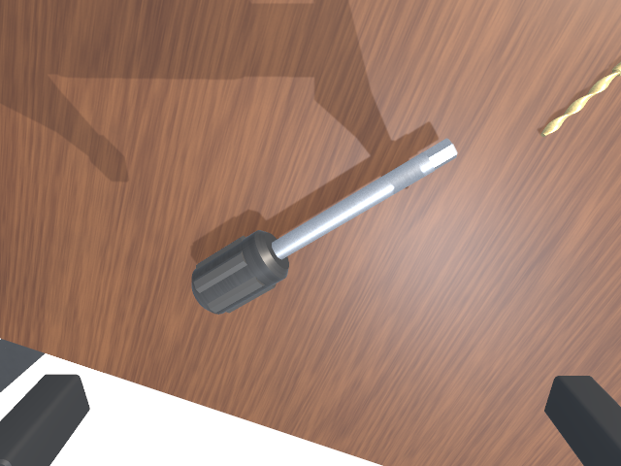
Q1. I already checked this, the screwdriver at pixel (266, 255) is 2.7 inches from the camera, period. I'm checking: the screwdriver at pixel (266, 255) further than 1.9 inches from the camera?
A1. yes

